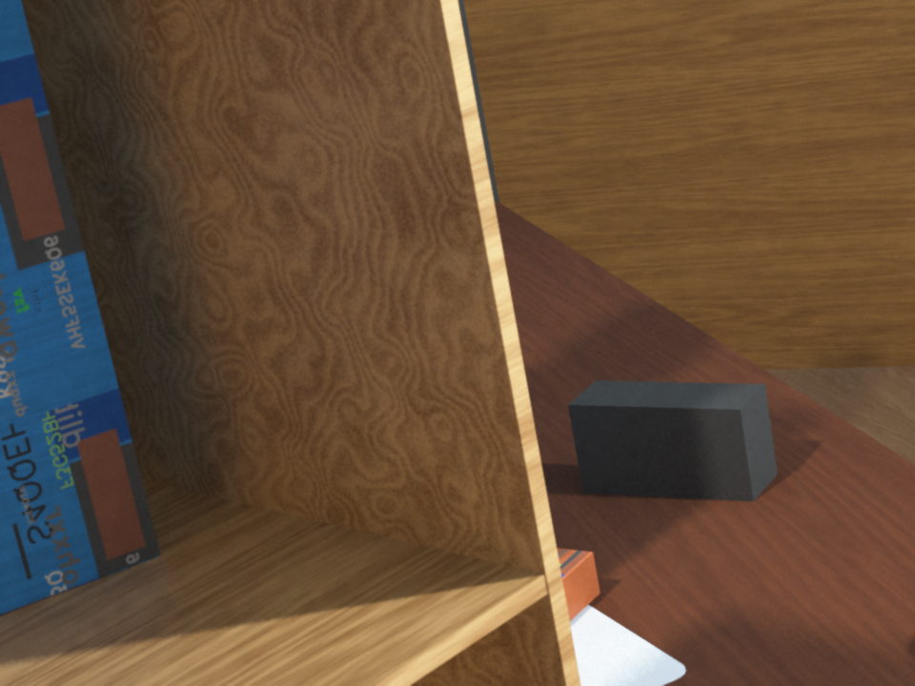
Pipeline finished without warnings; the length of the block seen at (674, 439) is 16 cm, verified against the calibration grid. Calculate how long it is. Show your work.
Real span = 16.0 cm (your figure)
No estimate is needed, so the answer is 16.0 cm.
